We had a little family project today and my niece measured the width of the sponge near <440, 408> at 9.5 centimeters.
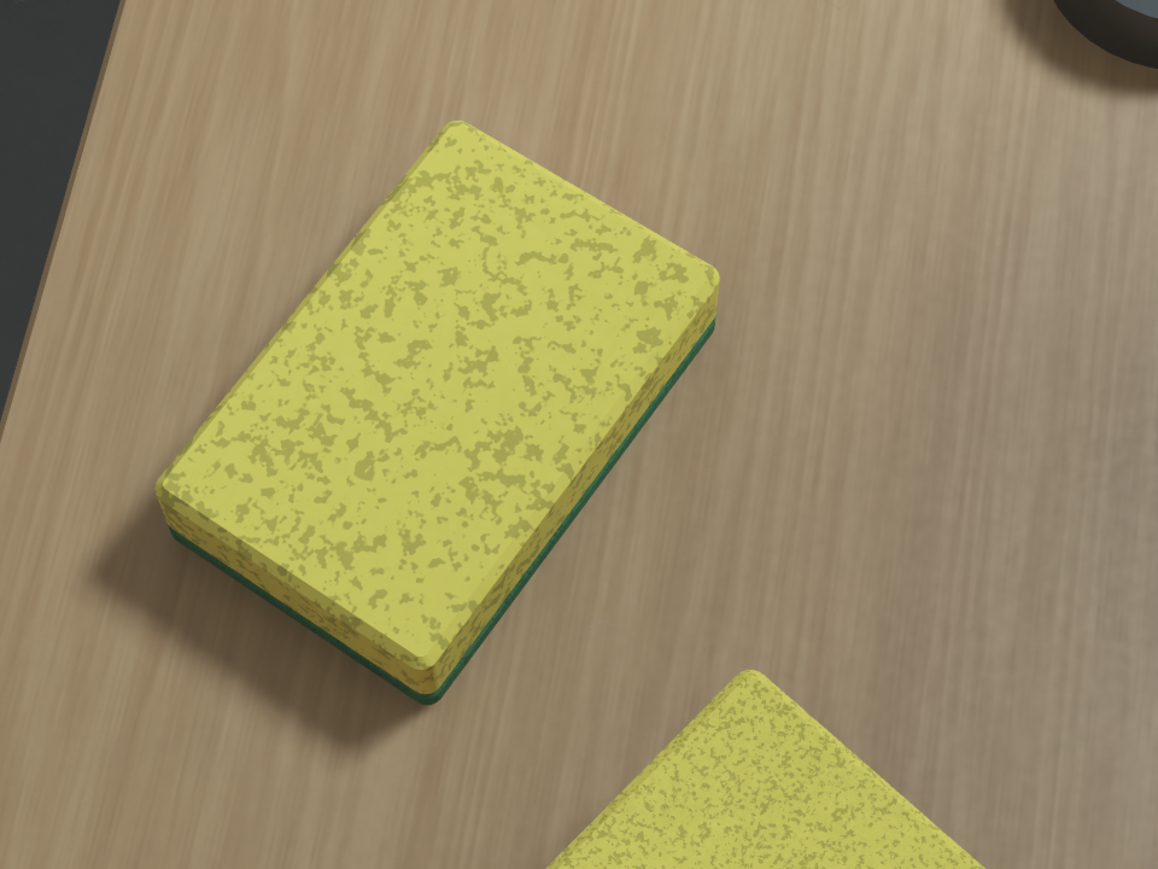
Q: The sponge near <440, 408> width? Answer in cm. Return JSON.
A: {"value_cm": 9.5}
